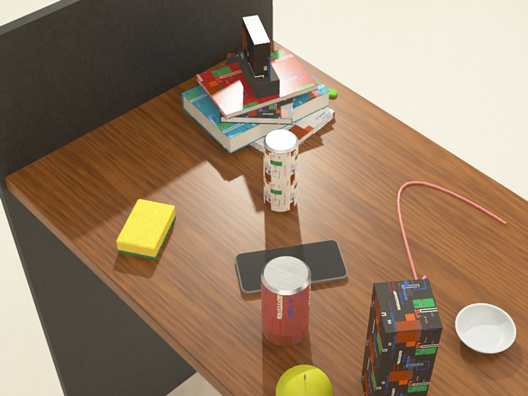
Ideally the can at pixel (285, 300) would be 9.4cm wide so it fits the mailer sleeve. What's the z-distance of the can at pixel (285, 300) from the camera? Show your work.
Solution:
Real span ≈ 6.4 cm
Opposite edges: (261, 301), (309, 301)
Span in the image = 309 - 261 = 48 px
Focal length ≈ 860 px
Distance from the camera = focal length * real span / span in the image = 860 * 6.4 / 48 = 114.7 cm
